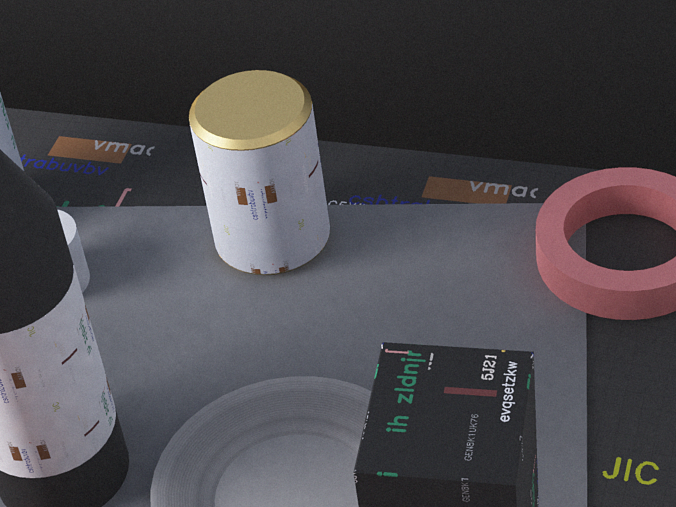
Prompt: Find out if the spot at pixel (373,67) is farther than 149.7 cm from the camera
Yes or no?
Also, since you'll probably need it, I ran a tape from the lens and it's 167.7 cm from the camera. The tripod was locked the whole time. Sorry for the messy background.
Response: yes

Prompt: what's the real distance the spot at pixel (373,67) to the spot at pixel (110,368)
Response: 60.1 cm

